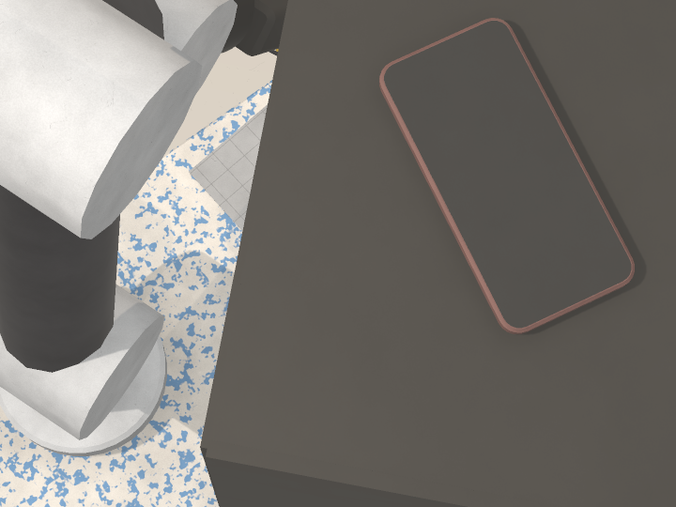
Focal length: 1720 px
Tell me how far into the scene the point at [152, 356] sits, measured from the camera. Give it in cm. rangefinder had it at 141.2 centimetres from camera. 141.2
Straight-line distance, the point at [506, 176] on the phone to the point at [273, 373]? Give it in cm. 14.9
